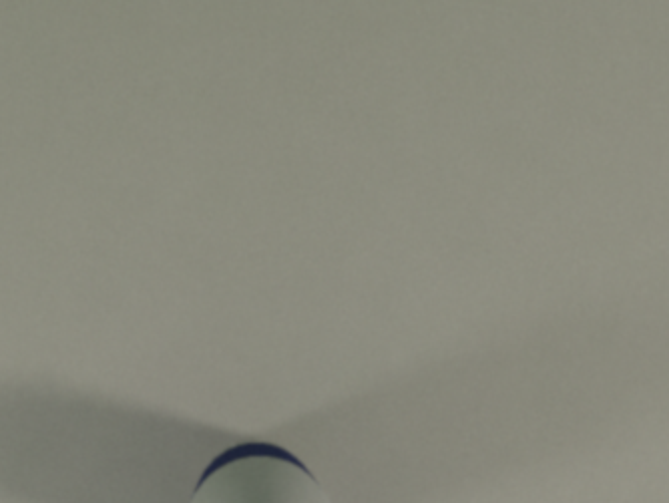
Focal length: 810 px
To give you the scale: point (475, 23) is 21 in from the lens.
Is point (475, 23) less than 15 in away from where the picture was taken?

Nope.

